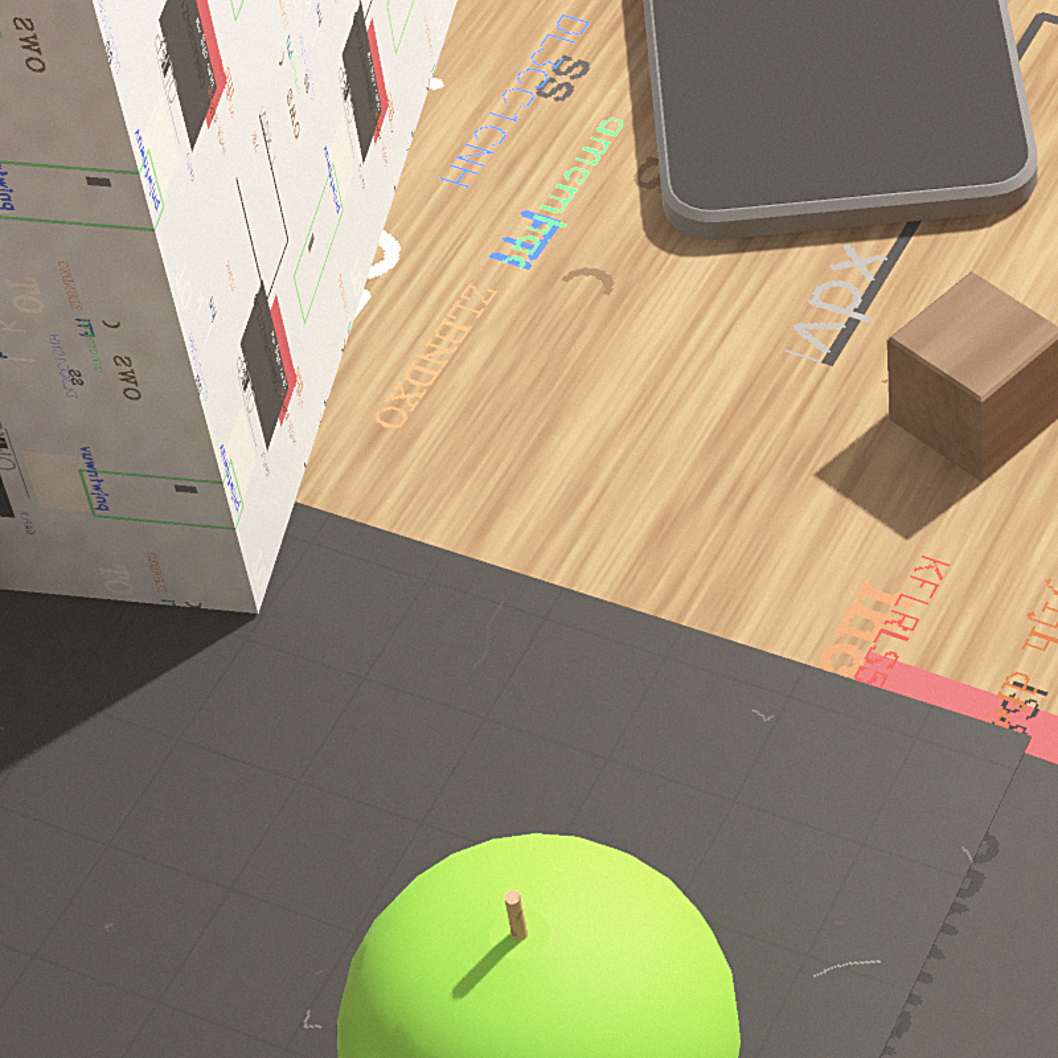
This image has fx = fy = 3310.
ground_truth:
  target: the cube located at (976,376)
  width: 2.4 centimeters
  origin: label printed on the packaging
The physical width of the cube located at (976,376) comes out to 2.4 centimeters.
